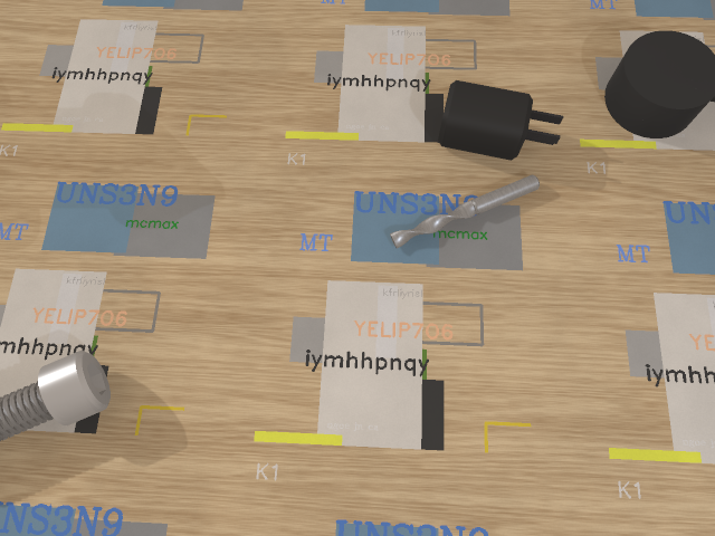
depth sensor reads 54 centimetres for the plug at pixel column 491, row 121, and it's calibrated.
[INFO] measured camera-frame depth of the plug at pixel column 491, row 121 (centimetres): 54
